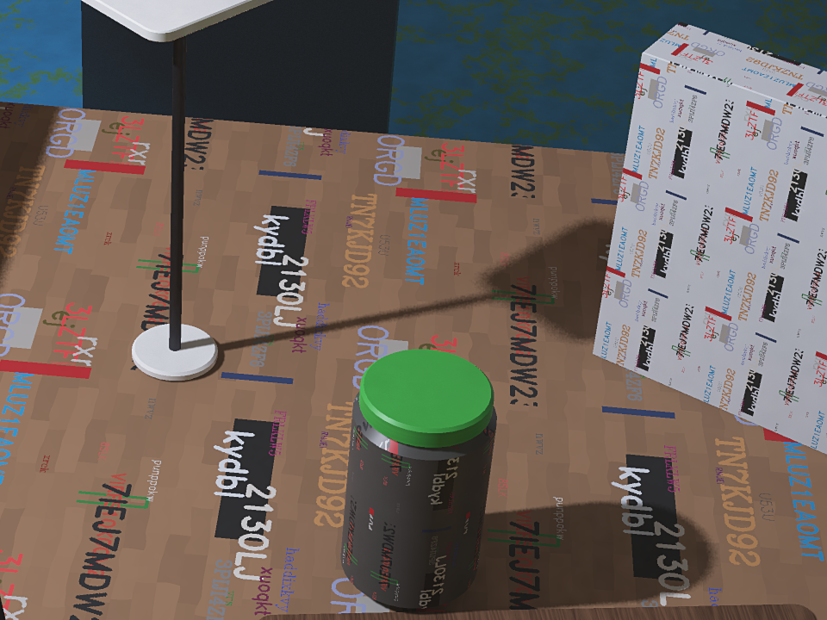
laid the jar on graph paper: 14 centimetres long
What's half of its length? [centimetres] 7 centimetres.
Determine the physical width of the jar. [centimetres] 7 centimetres.
